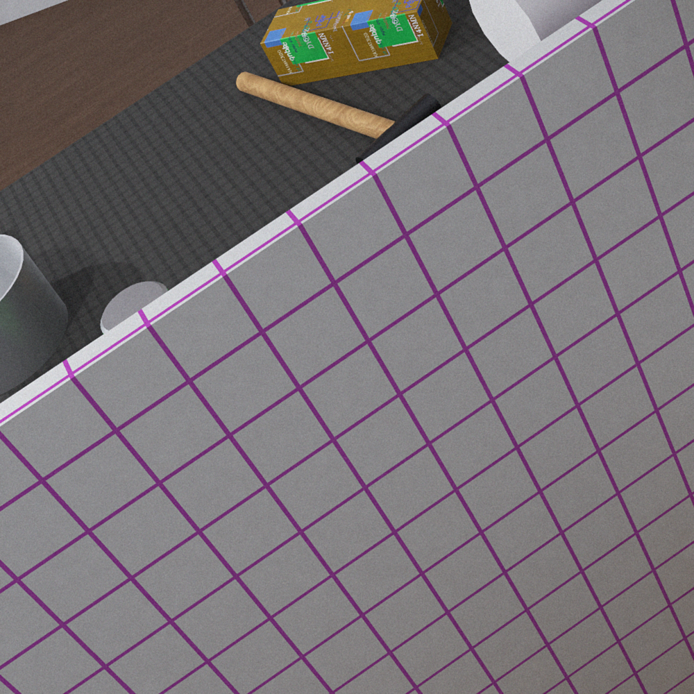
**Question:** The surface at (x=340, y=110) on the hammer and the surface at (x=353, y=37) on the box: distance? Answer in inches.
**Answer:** 4.2 inches

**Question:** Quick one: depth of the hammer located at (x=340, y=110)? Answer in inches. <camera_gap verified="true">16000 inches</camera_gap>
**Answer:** That 16000 inches doesn't fit this picture. I'd estimate 59.9 inches.

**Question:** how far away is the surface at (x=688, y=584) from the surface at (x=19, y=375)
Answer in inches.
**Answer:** 29.2 inches

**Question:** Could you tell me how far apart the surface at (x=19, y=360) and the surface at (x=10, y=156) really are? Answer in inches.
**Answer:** 97.6 inches

